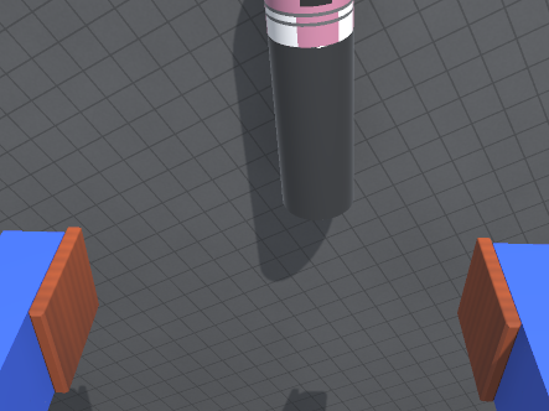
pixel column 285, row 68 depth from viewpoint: 5.1 in.
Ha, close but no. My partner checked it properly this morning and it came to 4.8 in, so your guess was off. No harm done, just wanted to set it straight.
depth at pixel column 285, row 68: 4.8 in.
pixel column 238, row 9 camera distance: 5.2 in.
